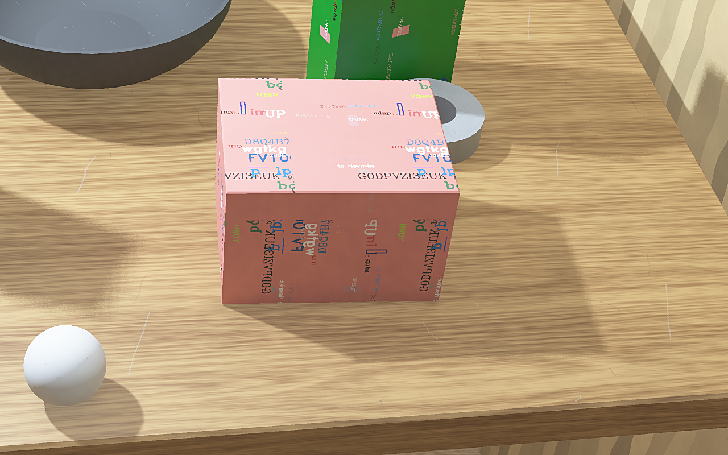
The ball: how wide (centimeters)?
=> ~3.9cm
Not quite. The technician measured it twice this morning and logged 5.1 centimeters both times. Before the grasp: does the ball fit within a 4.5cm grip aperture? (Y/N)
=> N
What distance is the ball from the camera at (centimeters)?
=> ~80.2cm
